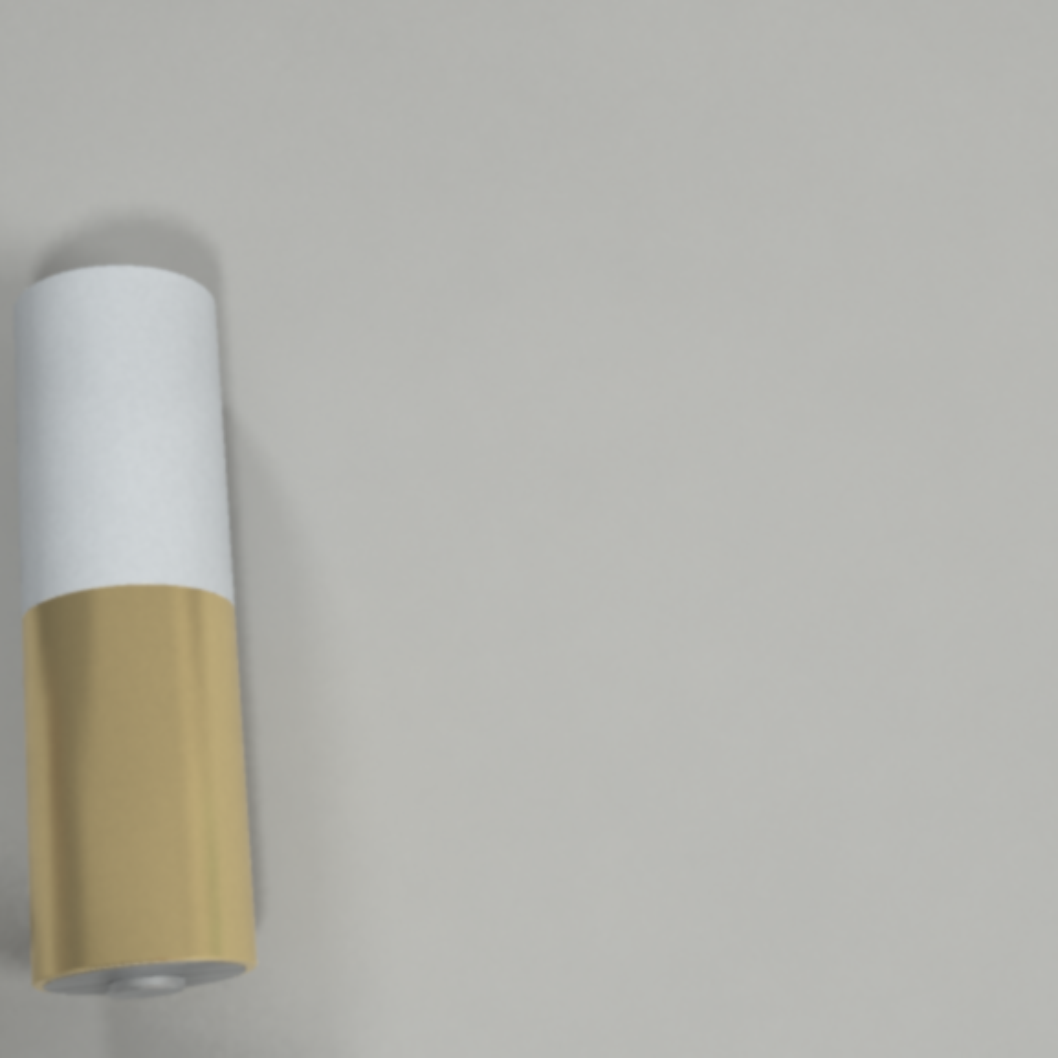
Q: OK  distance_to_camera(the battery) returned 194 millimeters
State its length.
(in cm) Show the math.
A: Depth ≈ 19.4 cm (your figure)
Edges: (125, 265), (144, 997)
Size in pixels = sqrt((144 - 125)^2 + (997 - 265)^2) = 732 px
Focal length ≈ 2050 px
Physical size = depth * size in pixels / focal length = 19.4 * 732 / 2050 = 6.9 cm
